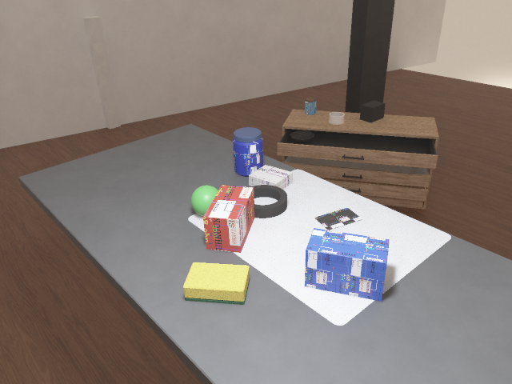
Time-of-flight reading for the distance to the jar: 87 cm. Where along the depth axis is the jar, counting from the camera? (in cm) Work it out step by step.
Depth ≈ 87.0 cm (from the question)
There's nothing to calculate: the depth is 87.0 cm.
